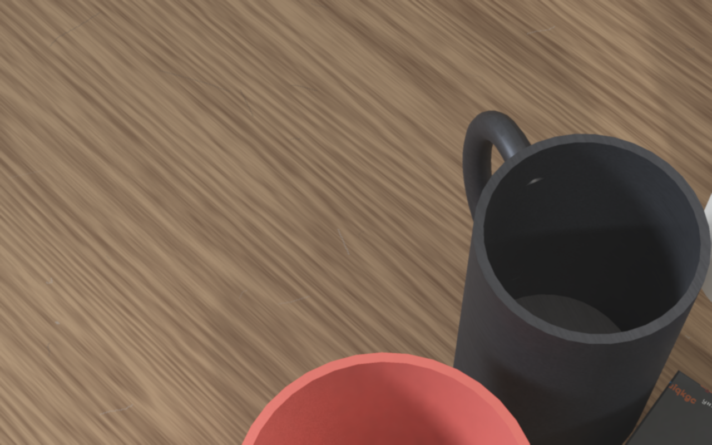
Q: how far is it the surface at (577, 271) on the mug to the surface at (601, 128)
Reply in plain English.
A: Measured point to point, the surface at (577, 271) on the mug and the surface at (601, 128) are 3.2 inches apart.
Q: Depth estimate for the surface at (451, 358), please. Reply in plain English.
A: Along the camera's viewing axis, the surface at (451, 358) is 20.8 inches out.
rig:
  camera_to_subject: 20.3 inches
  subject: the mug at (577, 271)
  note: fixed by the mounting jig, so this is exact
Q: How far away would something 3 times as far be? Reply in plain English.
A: Going by the figure you gave, it's 60.9 inches.
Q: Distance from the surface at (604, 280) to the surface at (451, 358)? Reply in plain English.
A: A string stretched from the surface at (451, 358) to the surface at (604, 280) would measure 2.4 inches.
